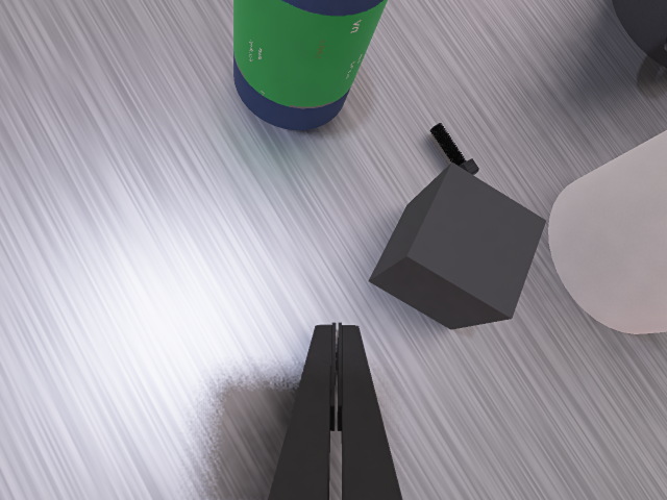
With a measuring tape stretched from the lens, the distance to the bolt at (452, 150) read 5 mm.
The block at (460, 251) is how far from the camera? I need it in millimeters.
roughly 126 mm
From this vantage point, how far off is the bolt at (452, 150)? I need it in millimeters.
About 174 mm, going by the photo. Is 5 mm a typo?
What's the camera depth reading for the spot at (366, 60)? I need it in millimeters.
roughly 184 mm
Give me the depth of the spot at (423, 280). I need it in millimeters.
roughly 131 mm
